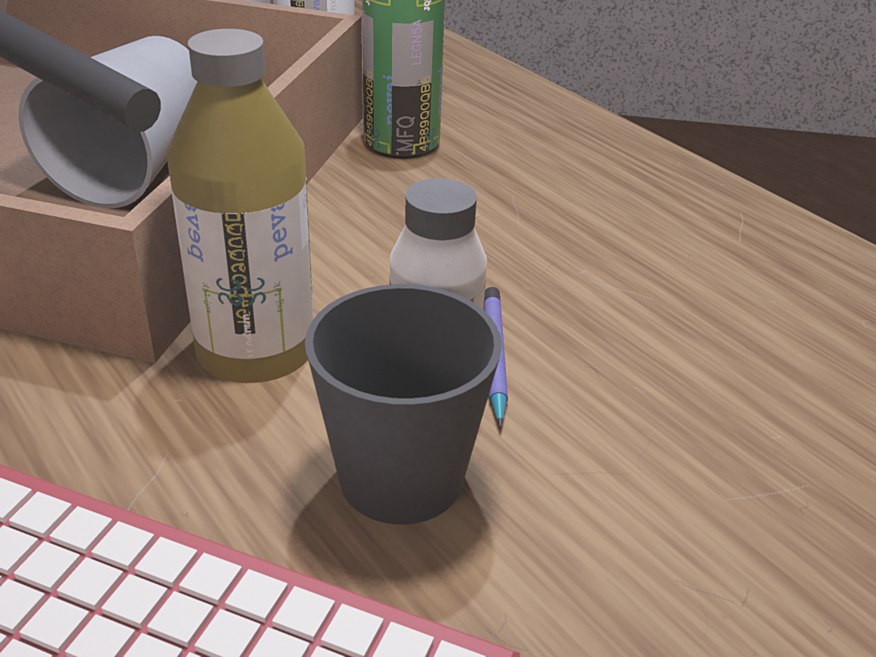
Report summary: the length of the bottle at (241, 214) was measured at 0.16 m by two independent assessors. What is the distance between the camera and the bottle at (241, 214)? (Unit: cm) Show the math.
True span = 16.0 cm (your figure)
Endpoints: (218, 29), (267, 380)
Span in the image = √((267 − 218)² + (380 − 29)²) = 354 px
Focal length ≈ 960 px
Distance from the camera = focal length × true span / span in the image = 960 × 16.0 / 354 = 43.4 cm
